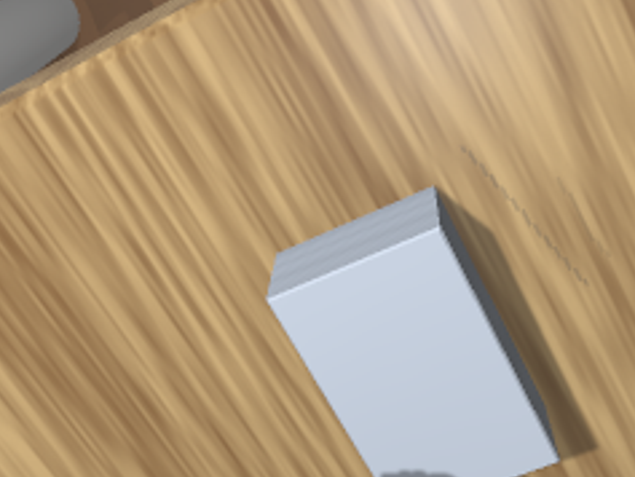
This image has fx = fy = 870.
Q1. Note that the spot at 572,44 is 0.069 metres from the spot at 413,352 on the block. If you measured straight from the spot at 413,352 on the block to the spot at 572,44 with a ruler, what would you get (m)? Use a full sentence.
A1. Between the spot at 413,352 on the block and the spot at 572,44, the distance is 0.069 metres.

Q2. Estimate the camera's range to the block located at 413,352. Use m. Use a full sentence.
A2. The block located at 413,352 is at a depth of 0.178 metres.

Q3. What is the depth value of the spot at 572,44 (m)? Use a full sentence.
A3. The distance between the lens and the spot at 572,44 is 0.166 metres.

